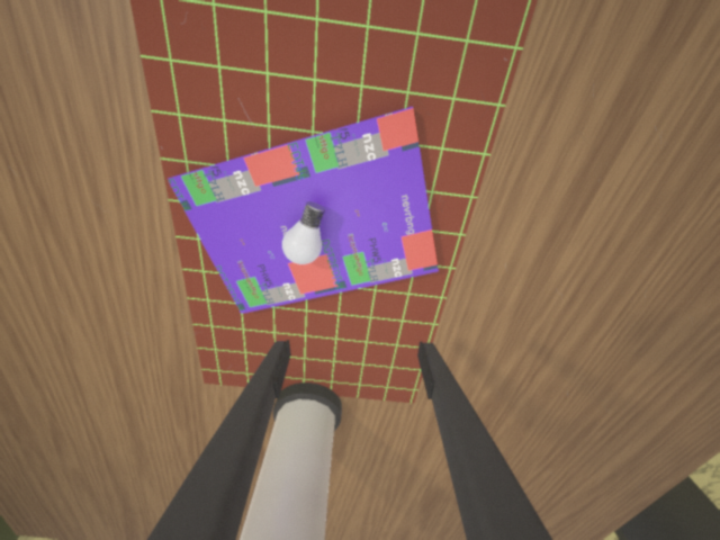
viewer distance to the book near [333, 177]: 24 centimeters
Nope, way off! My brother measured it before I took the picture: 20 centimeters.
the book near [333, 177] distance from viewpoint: 20 centimeters
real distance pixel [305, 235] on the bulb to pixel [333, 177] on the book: 5 centimeters
